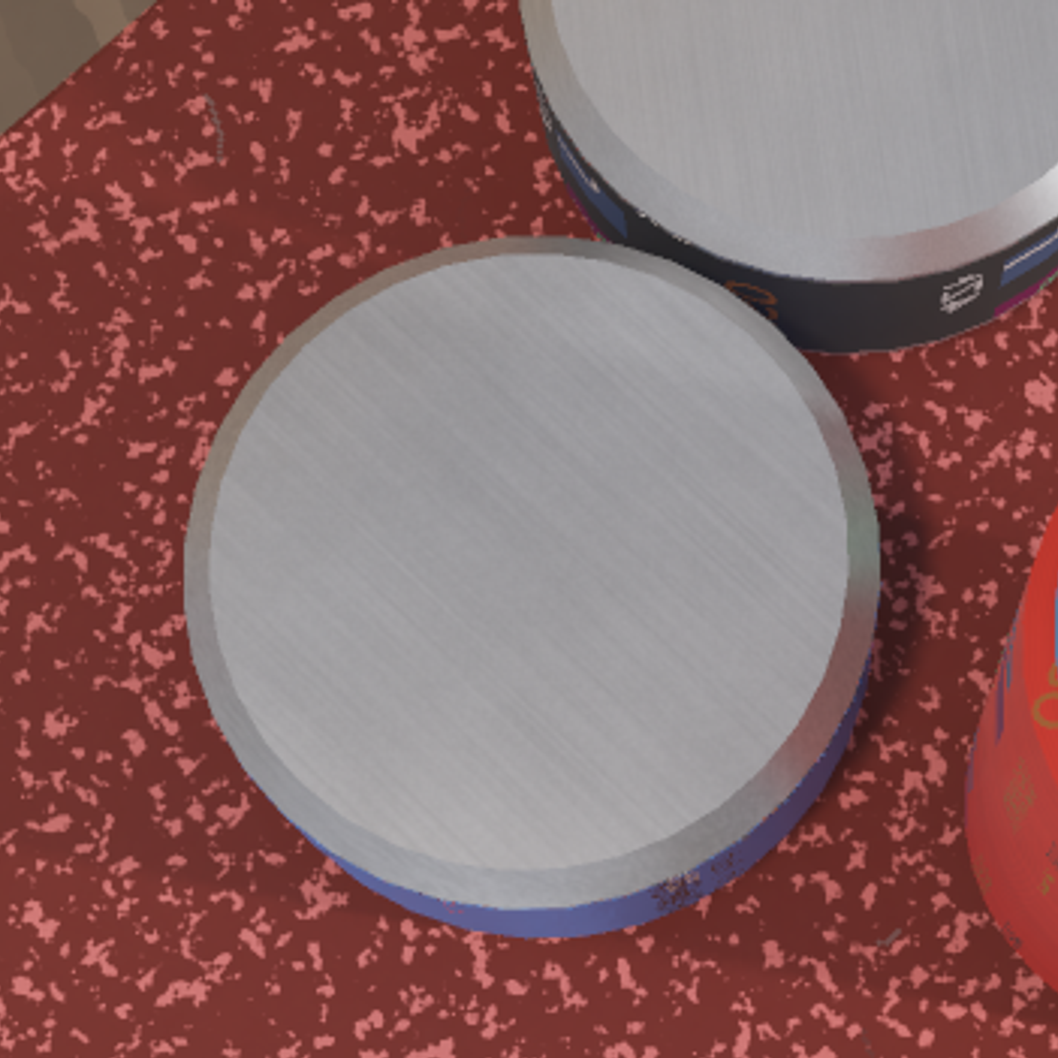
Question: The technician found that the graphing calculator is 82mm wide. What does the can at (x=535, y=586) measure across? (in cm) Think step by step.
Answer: Depth ≈ 32.7 cm
Opposite edges: (185, 586), (878, 586)
Size in the image = 878 - 185 = 693 px
Focal length ≈ 2700 px
Physical size = depth × size in the image / focal length = 32.7 × 693 / 2700 = 8.4 cm
